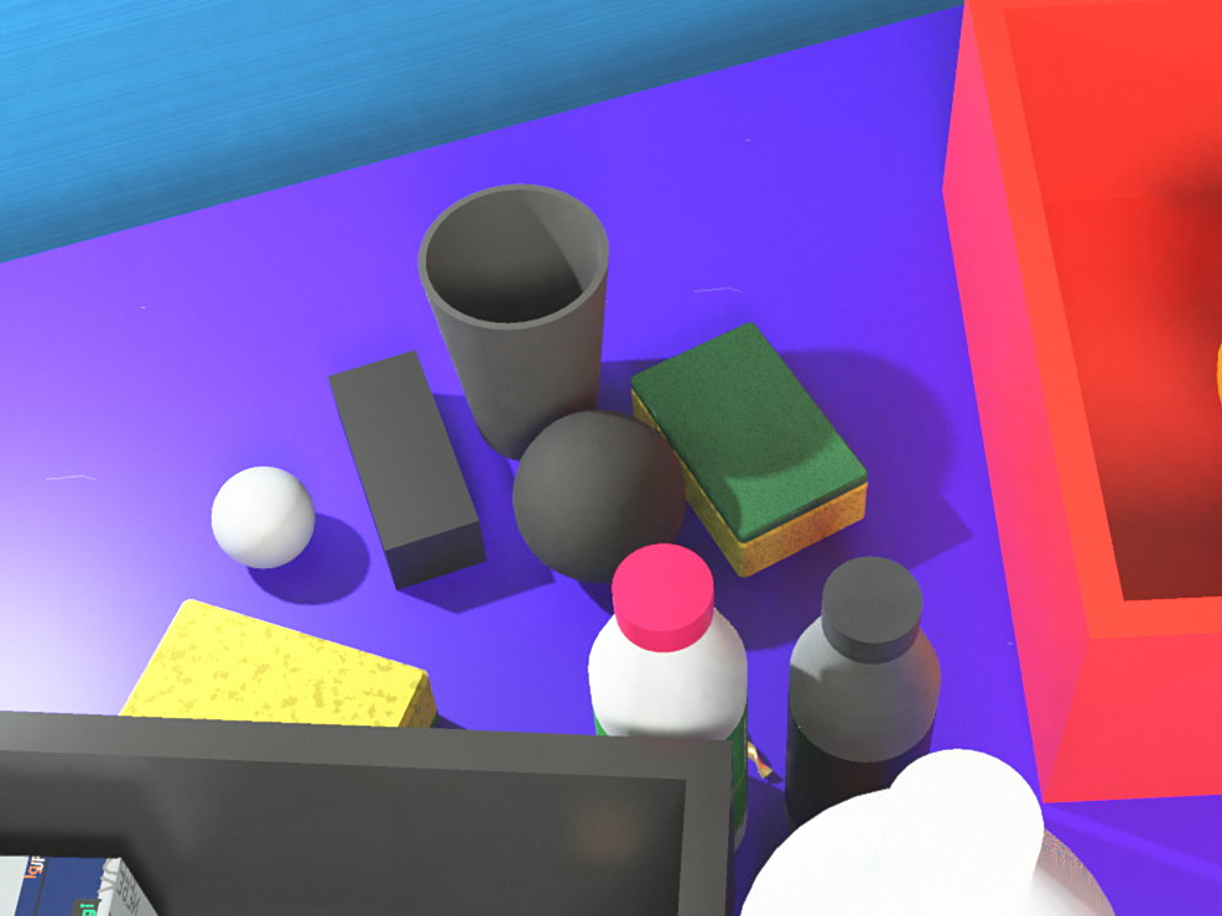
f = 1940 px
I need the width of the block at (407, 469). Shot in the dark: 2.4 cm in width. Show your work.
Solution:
Distance ~ 76.2 cm
Edge pixels: (360, 483), (453, 453)
Size in the image = sqrt((453 - 360)**2 + (483 - 453)**2) = 98 px
Real size = distance * size in the image / focal length = 76.2 * 98 / 1940 = 3.8 cm
